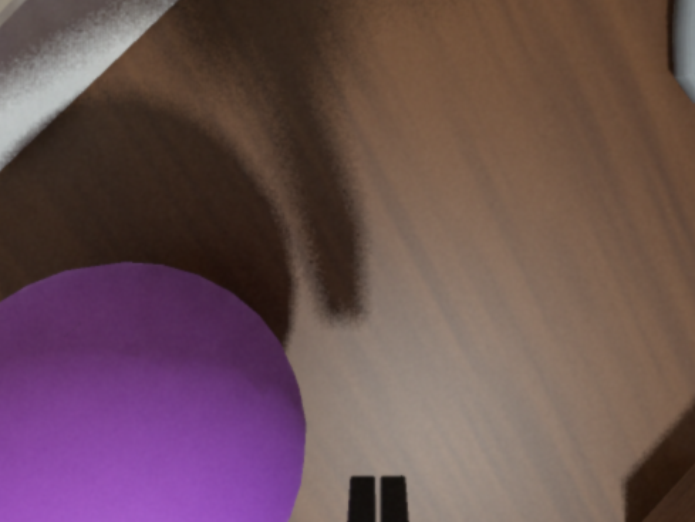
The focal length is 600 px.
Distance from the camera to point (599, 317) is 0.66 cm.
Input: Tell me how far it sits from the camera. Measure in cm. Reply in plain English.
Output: That 0.66 cm doesn't fit this picture. I'd estimate 14.2 cm.
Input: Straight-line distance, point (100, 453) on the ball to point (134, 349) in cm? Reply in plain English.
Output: About 1.5 cm, straight-line.
